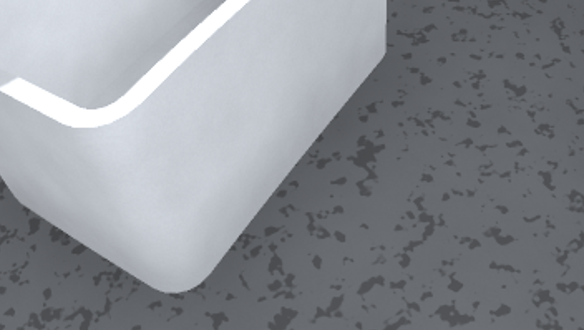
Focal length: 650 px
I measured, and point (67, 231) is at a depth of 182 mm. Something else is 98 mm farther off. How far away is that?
280 mm
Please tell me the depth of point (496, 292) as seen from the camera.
157 mm
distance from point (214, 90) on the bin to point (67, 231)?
73 mm
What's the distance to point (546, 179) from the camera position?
178 mm
